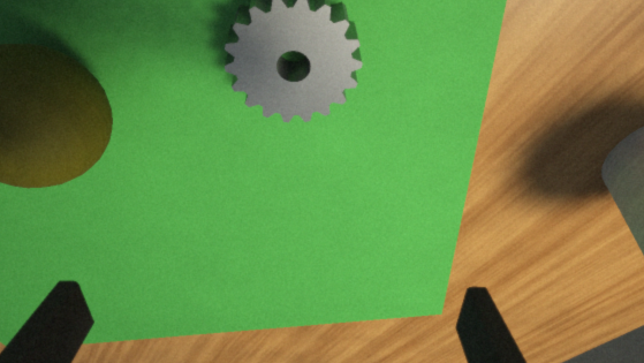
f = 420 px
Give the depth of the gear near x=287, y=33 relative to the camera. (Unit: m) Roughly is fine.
The distance between the lens and the gear near x=287, y=33 is 0.16 m.

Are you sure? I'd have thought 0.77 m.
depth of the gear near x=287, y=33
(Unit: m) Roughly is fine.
In camera coordinates, the gear near x=287, y=33 has a depth of 0.16 m.

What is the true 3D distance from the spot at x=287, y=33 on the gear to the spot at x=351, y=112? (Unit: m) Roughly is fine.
As the crow flies, the spot at x=287, y=33 on the gear to the spot at x=351, y=112 is 0.06 m.

